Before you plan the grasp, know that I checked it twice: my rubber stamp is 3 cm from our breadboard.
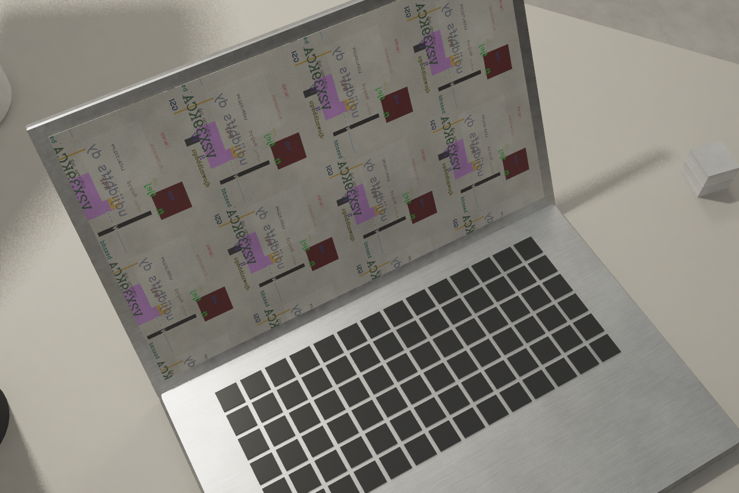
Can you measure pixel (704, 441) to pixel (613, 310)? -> They're about 10.9 cm apart.
